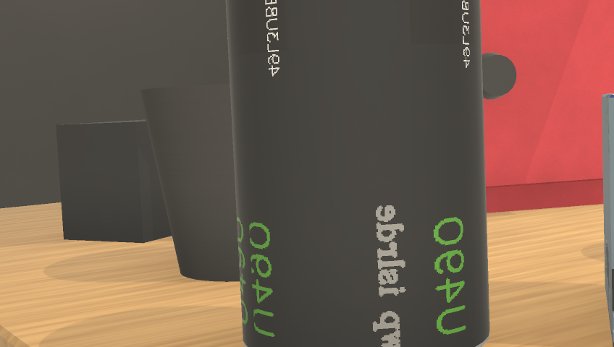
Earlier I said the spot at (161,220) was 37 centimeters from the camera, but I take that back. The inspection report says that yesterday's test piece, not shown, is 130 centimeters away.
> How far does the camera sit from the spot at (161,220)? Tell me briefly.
Measured from the camera, the spot at (161,220) is 50.9 centimeters away.
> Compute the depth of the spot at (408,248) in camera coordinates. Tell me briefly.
The depth of the spot at (408,248) is 22.8 centimeters.
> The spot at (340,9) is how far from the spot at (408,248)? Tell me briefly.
A string stretched from the spot at (408,248) to the spot at (340,9) would measure 6.4 centimeters.
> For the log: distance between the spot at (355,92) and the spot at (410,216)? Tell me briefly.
Going straight from the spot at (355,92) to the spot at (410,216) covers 3.5 centimeters.
